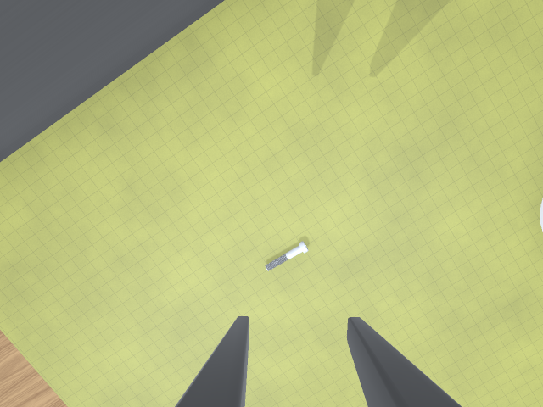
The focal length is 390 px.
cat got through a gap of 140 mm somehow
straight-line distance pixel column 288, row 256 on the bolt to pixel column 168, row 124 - 140 mm.
